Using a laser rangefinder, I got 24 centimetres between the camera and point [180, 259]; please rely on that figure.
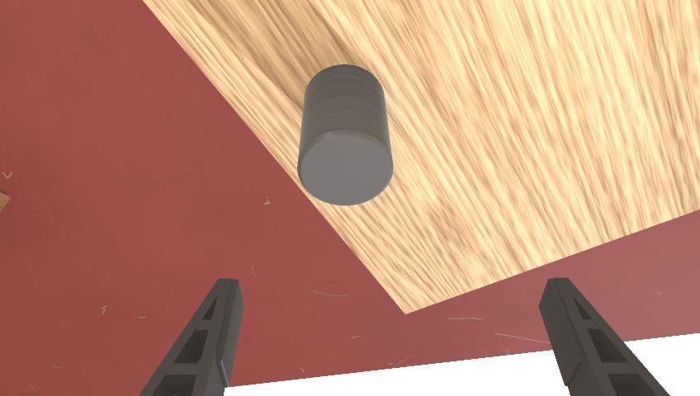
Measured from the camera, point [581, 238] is 23.4 centimetres away.
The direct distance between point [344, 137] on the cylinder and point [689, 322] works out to 23 centimetres.
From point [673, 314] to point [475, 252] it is 11.8 centimetres.
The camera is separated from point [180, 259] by 24 centimetres.
